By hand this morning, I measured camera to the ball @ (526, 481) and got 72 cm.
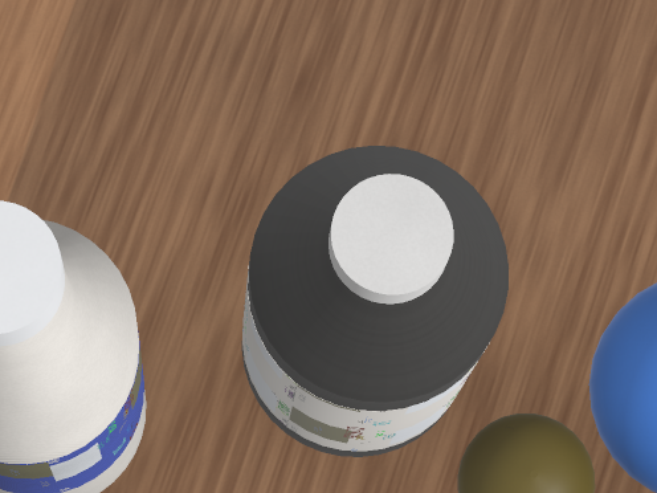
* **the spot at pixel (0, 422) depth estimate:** 61.9 cm
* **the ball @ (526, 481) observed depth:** 72 cm
